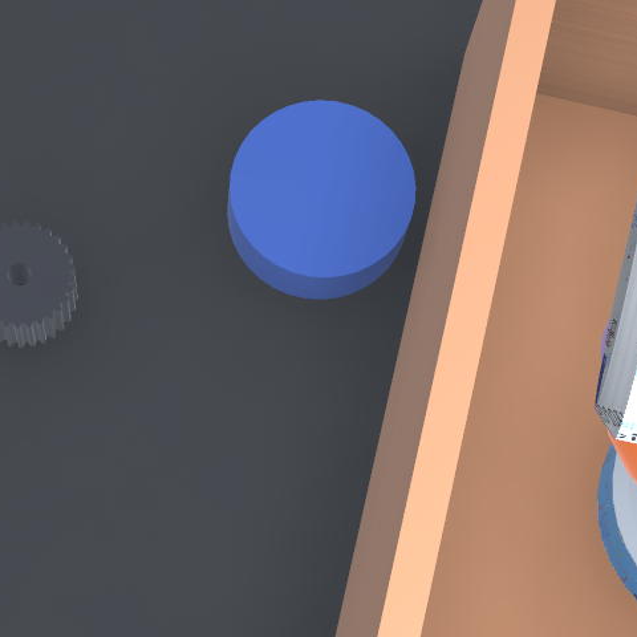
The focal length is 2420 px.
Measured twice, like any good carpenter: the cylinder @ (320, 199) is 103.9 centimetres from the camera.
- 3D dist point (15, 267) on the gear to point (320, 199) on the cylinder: 13.4 centimetres
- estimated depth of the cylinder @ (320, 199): 103.9 centimetres
